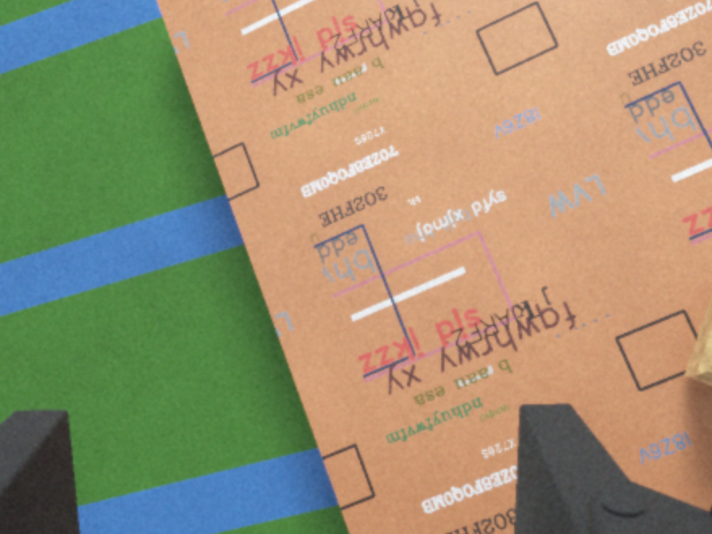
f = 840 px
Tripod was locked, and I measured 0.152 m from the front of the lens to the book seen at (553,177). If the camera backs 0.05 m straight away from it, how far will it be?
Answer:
0.202 m
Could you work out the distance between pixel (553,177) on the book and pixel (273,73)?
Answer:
0.06 m
